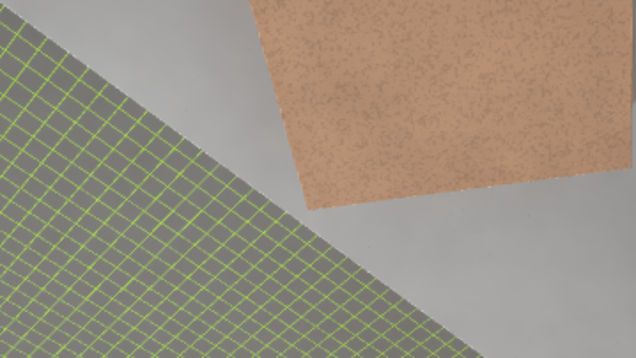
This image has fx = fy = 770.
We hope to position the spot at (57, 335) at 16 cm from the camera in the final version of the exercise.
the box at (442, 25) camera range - 38 cm
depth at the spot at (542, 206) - 50 cm
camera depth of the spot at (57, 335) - 162 cm
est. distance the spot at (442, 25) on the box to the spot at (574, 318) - 28 cm
